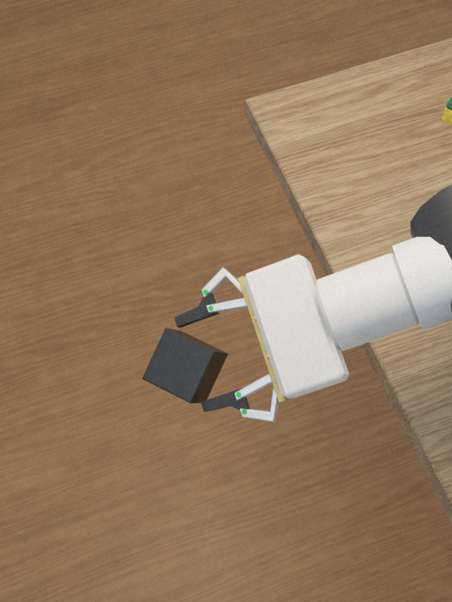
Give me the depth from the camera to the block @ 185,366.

755 mm

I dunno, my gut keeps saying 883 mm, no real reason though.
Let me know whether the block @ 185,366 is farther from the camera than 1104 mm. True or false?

false

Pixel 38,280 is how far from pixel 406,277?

1294 mm

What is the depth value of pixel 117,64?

2163 mm

